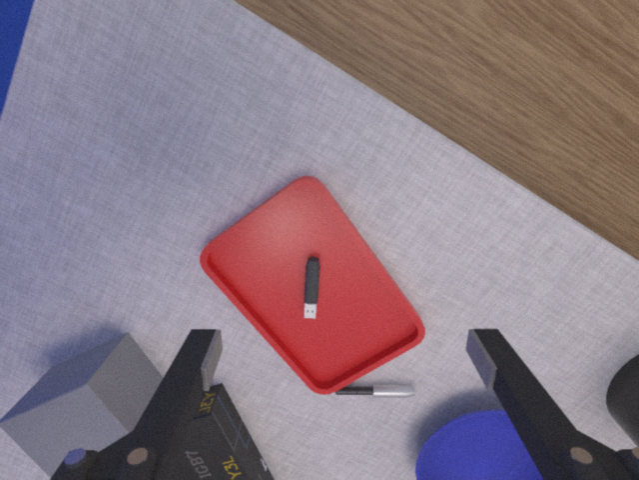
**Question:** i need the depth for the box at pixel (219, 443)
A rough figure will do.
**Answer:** 31 cm

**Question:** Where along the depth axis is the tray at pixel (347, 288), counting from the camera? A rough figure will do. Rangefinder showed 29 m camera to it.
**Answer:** Roughly 29 cm. The 29 m figure must have the wrong number or unit.

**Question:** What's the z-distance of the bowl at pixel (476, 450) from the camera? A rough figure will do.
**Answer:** 34 cm

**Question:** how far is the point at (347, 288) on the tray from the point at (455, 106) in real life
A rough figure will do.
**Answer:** 78 cm

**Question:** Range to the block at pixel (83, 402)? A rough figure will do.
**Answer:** 26 cm

